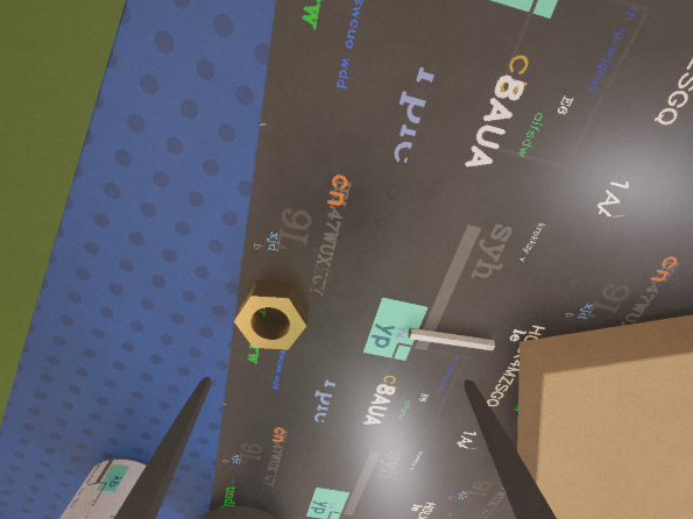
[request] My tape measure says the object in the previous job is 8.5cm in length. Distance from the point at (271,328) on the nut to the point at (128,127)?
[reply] 14cm
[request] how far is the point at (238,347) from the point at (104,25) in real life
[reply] 80.5cm
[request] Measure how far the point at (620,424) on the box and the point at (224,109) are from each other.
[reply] 31.4cm
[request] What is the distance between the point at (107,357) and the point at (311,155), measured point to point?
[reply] 21cm
